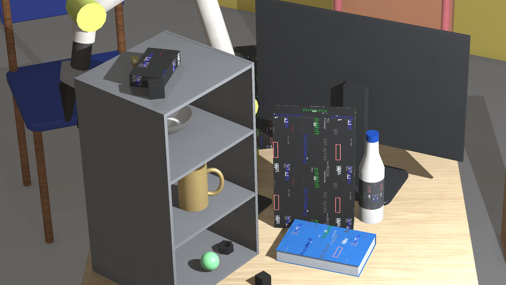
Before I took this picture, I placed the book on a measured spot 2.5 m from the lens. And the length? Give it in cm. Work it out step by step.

Distance from the camera = 250.0 cm (as stated)
Endpoints: (282, 239), (369, 256)
Apparent size = √((369 − 282)² + (256 − 239)²) = 89 px
Focal length ≈ 1480 px
Real size = distance from the camera × apparent size / focal length = 250.0 × 89 / 1480 = 15.0 cm
